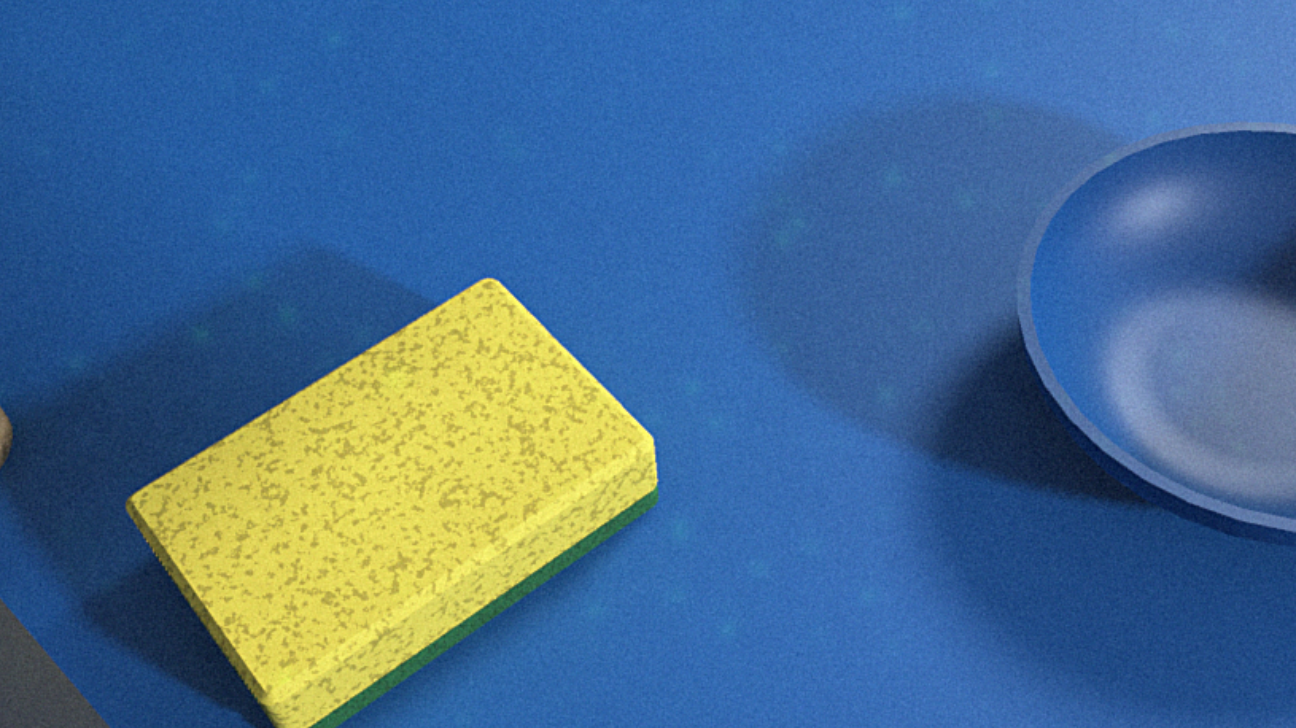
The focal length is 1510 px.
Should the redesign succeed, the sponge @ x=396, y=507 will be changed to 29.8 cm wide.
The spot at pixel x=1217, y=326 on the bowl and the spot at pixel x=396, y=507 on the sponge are 20.3 cm apart.
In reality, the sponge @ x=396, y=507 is 6.9 cm wide.
